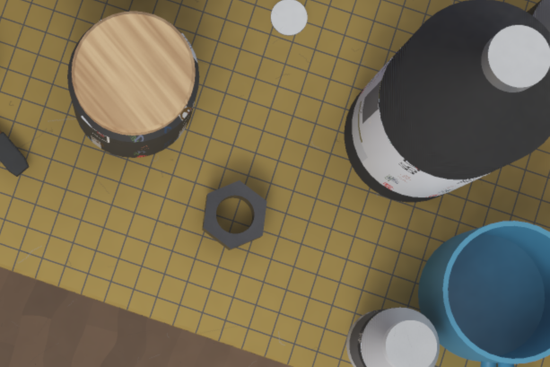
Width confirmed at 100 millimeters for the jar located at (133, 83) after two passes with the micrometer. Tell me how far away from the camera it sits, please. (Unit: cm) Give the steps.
Physical size = 10.0 cm (your figure)
Opposite edges: (72, 100), (197, 67)
Apparent size = √((197 − 72)² + (100 − 67)²) = 129 px
Focal length ≈ 1650 px
Distance = focal length × physical size / apparent size = 1650 × 10.0 / 129 = 127.9 cm
